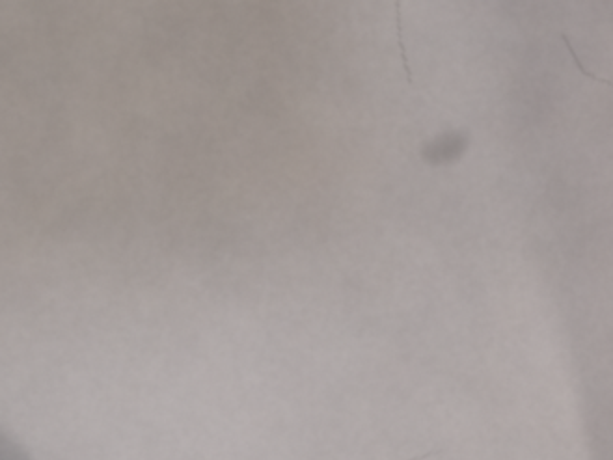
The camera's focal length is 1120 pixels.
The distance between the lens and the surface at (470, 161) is 118 mm.
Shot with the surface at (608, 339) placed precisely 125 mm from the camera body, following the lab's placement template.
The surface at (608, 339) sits 125 mm from the camera.
